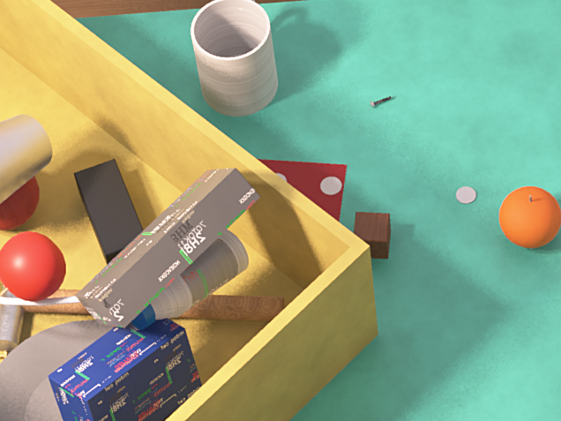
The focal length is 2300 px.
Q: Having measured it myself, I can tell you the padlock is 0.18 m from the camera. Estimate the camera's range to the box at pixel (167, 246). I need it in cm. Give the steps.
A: Physical size ≈ 19.5 cm
Endpoints: (94, 316), (242, 176)
Size in pixels = √((242 − 94)² + (316 − 176)²) = 204 px
Depth = focal length × physical size ÷ size in pixels = 2300 × 19.5 ÷ 204 = 219.9 cm
